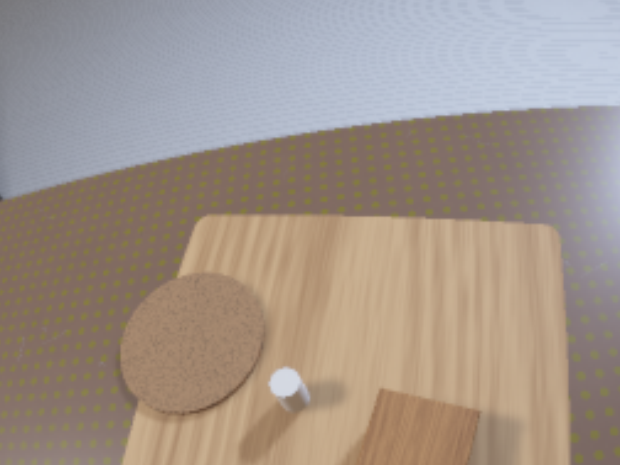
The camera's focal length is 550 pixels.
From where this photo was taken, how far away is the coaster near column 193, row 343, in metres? 0.314
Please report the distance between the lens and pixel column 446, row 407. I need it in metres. 0.237
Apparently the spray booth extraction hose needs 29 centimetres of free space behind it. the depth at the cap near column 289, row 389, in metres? 0.262
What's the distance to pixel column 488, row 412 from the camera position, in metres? 0.257
